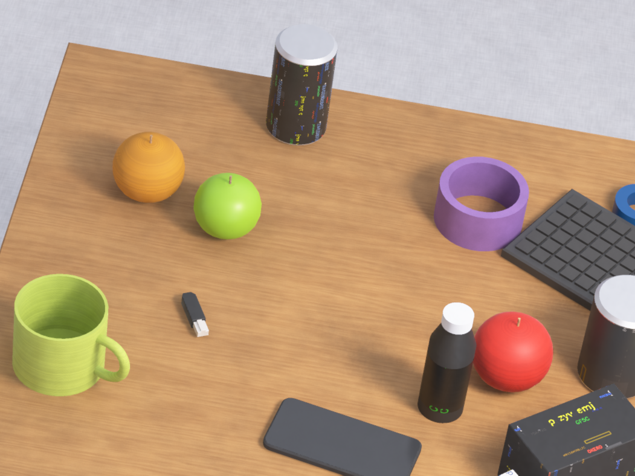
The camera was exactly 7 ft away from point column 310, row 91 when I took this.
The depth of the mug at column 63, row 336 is 7 ft.
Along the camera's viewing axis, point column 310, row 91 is 7 ft out.
